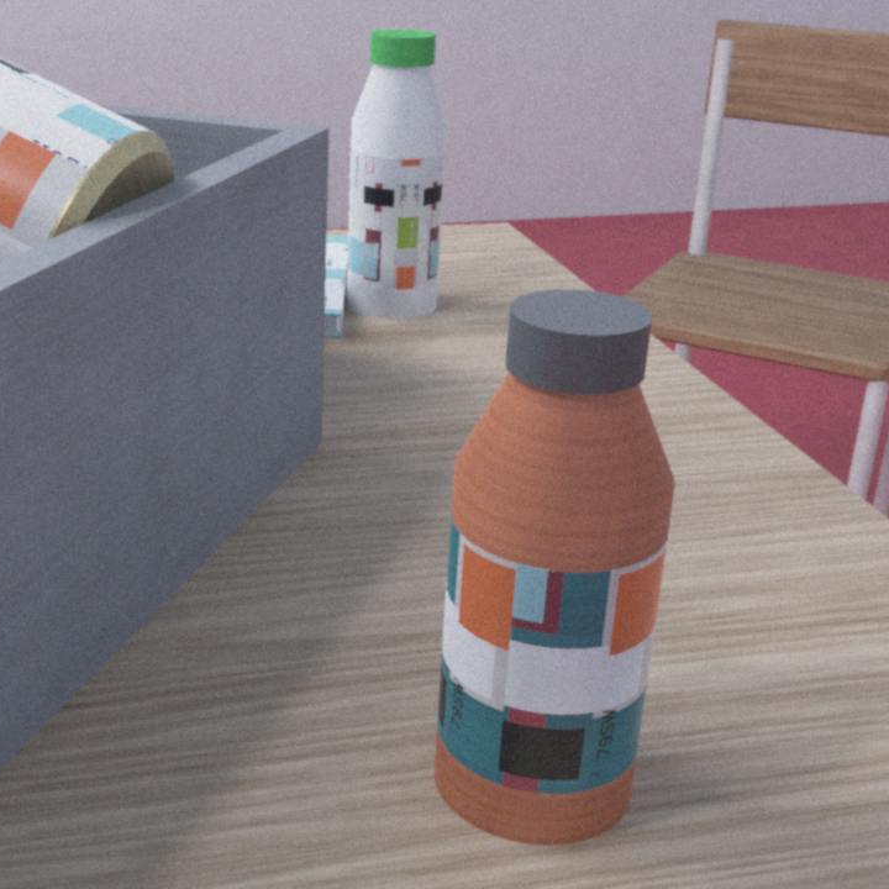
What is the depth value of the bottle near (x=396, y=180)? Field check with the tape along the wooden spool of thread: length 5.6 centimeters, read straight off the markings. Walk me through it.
Actual size ≈ 13.3 cm
Edges: (391, 319), (403, 29)
Size in the image = √((403 − 391)² + (319 − 29)²) = 290 px
Focal length ≈ 1370 px
Distance from the camera = focal length × actual size ÷ size in the image = 1370 × 13.3 ÷ 290 = 62.8 cm
